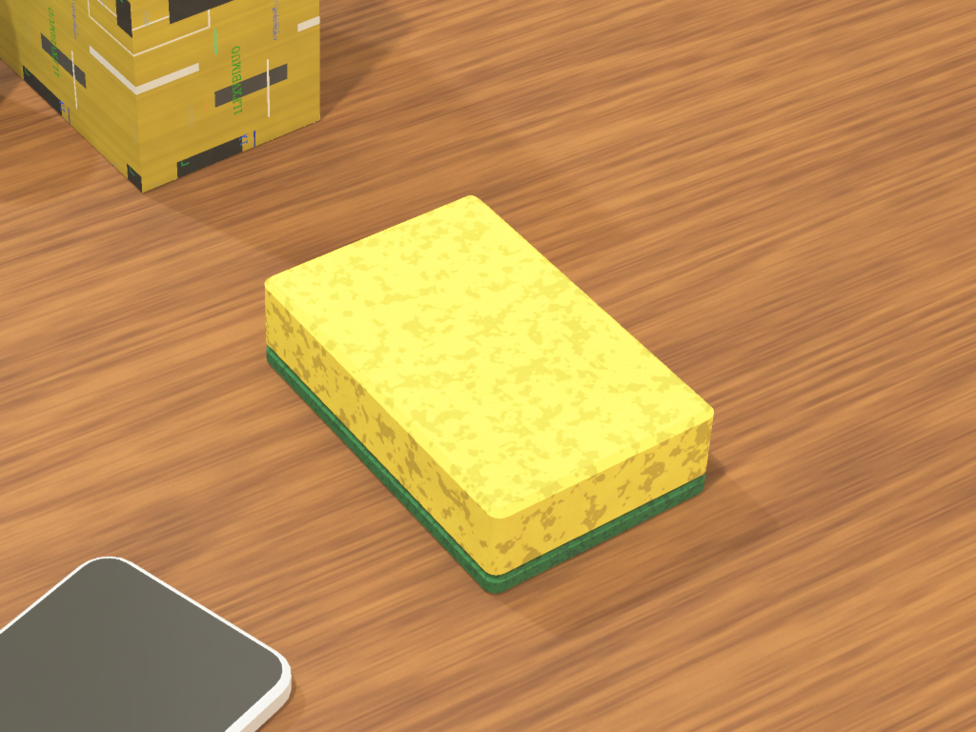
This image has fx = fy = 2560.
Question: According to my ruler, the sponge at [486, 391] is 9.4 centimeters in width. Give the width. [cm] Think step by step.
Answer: True span ≈ 9.4 cm, as given
So the width is 9.4 cm.
